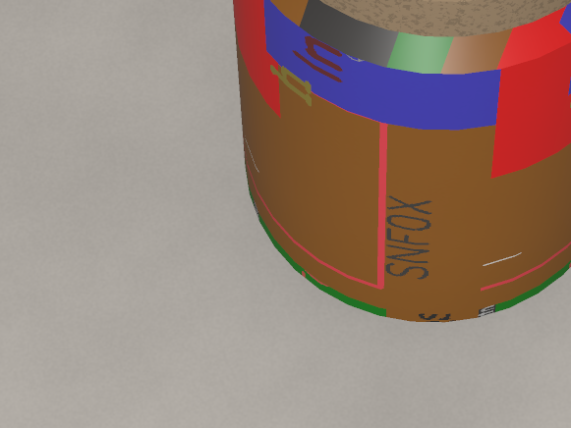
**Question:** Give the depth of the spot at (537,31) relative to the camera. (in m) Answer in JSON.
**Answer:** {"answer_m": 0.457}

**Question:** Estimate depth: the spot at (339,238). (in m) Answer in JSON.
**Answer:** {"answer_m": 0.521}

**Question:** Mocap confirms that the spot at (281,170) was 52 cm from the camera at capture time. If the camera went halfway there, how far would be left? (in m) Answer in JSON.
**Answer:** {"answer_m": 0.26}

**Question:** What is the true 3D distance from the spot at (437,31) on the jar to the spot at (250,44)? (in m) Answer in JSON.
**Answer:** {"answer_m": 0.052}

